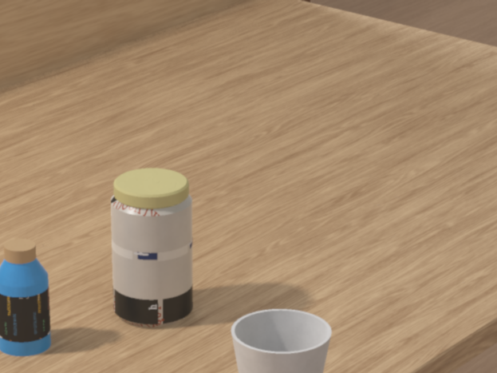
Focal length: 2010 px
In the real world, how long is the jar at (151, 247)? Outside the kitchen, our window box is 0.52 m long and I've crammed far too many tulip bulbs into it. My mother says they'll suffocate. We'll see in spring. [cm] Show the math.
Depth ≈ 198.0 cm
Edge pixels: (151, 168), (152, 327)
Span in the image = √((152 − 151)² + (327 − 168)²) = 159 px
True span = depth × span in the image / focal length = 198.0 × 159 / 2010 = 15.7 cm
